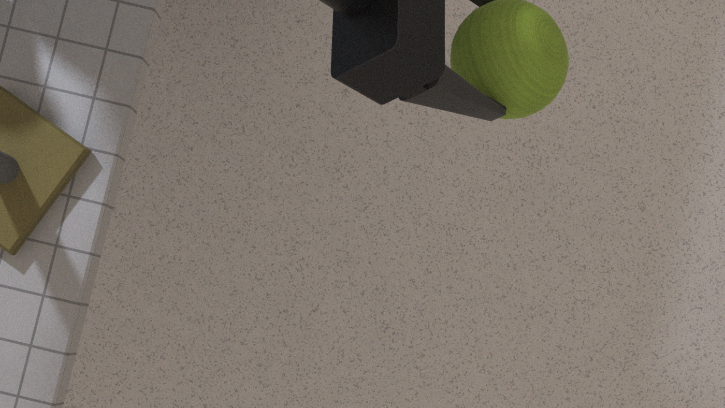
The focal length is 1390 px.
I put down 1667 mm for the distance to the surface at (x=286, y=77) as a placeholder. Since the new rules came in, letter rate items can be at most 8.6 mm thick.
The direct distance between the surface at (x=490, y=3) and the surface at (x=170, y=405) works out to 937 mm.
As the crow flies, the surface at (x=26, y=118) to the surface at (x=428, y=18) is 297 mm.
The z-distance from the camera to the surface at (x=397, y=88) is 721 mm.
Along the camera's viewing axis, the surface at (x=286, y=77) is 1641 mm out.
